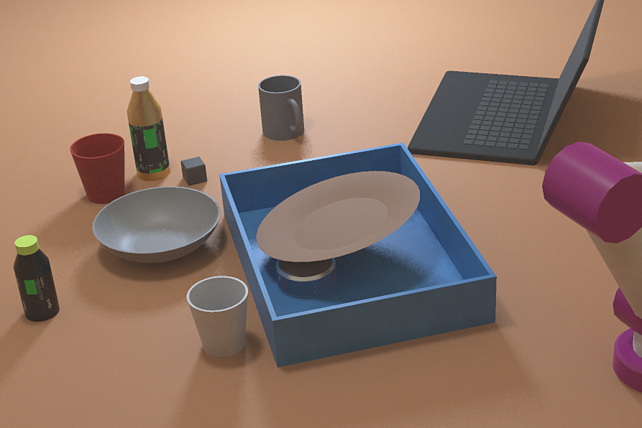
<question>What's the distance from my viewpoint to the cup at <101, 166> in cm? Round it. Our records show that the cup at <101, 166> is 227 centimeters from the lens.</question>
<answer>227 centimeters.</answer>
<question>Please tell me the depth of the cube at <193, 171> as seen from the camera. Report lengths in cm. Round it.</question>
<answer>The camera is 236 centimeters from the cube at <193, 171>.</answer>
